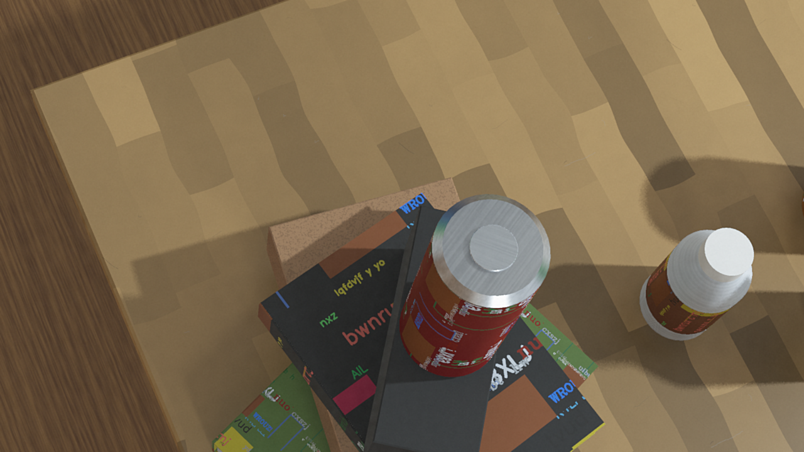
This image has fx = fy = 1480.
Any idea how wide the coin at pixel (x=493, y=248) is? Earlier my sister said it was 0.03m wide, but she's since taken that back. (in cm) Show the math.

Depth ≈ 64.6 cm
Edges: (471, 237), (514, 259)
Apparent size = sqrt((514 - 471)^2 + (259 - 237)^2) = 48 px
True size = depth * apparent size / focal length = 64.6 * 48 / 1480 = 2.1 cm
